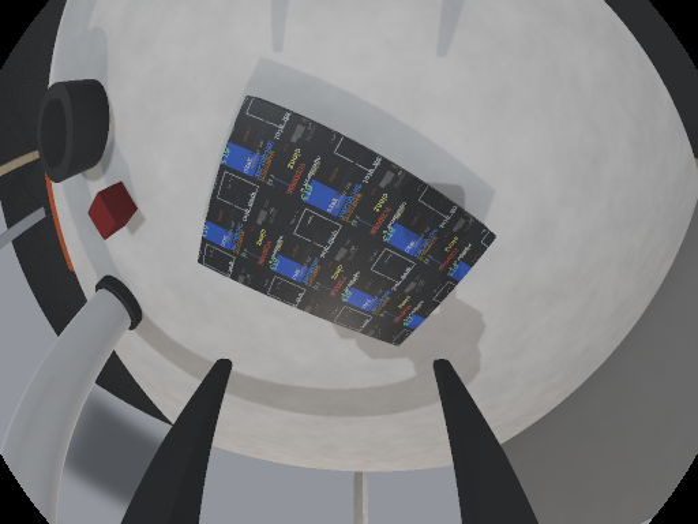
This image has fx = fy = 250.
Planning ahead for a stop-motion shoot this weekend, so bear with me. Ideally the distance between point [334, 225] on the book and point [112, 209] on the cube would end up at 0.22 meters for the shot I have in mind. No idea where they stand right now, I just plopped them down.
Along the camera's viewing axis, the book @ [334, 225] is 0.169 meters out.
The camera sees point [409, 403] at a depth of 0.357 meters.
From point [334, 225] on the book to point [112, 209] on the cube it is 0.212 meters.
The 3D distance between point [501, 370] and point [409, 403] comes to 0.159 meters.
